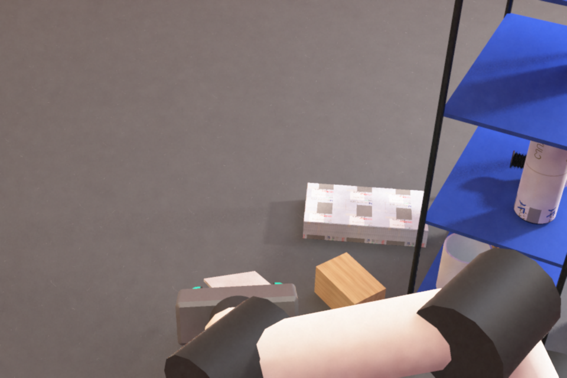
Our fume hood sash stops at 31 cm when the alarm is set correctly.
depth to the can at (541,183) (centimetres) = 101.5
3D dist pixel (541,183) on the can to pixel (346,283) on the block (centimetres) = 29.2
